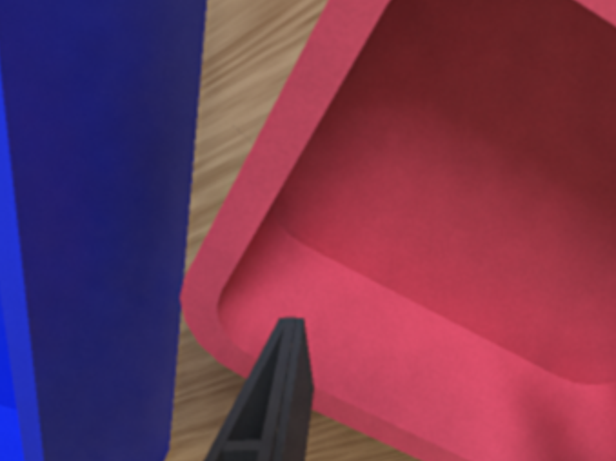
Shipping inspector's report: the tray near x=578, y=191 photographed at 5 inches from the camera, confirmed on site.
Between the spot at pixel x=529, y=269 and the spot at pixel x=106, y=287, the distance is 3 inches.
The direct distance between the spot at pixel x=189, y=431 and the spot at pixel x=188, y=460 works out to 0.6 inches.
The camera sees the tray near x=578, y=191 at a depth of 5 inches.
